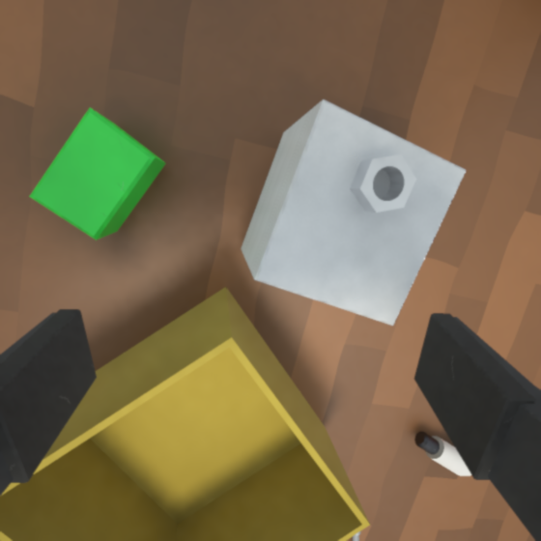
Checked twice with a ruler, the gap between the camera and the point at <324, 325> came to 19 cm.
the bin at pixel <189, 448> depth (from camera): 19.1 cm
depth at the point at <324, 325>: 19 cm
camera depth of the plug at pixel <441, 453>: 21 cm
